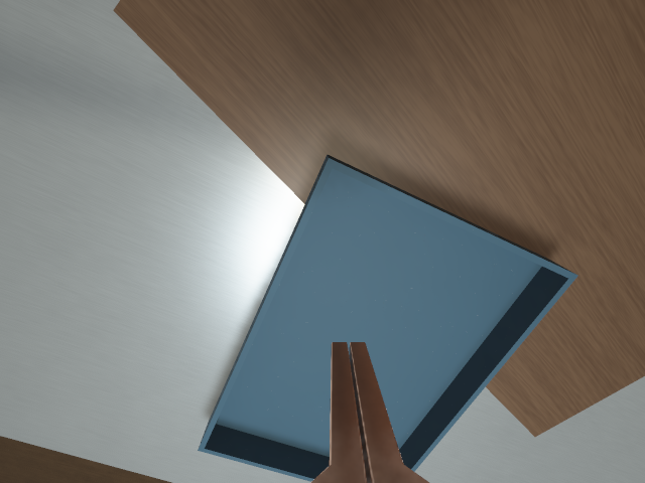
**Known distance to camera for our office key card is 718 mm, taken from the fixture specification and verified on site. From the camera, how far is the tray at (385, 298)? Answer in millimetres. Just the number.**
217

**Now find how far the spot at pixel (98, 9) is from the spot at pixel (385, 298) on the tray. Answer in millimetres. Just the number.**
238

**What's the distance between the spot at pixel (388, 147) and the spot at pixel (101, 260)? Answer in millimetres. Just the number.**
207

